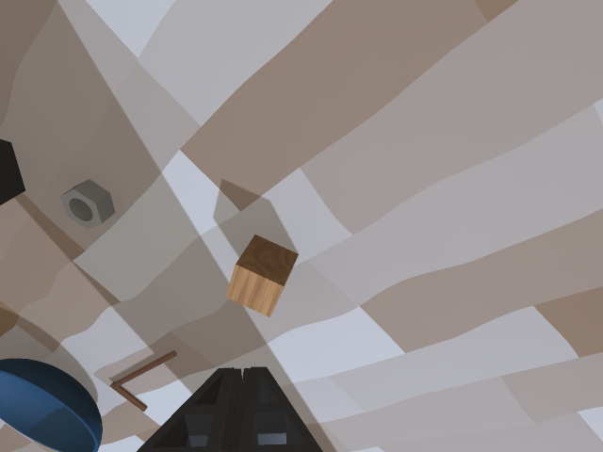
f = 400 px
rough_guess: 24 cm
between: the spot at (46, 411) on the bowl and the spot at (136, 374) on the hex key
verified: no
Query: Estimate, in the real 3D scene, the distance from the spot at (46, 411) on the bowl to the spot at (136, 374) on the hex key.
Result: Roughly 13.8 cm.
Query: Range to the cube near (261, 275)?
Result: Roughly 16 cm from the viewpoint.
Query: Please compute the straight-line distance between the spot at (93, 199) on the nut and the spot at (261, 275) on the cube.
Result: My estimate is 8.6 cm.
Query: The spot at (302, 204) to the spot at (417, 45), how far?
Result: My estimate is 7 cm.
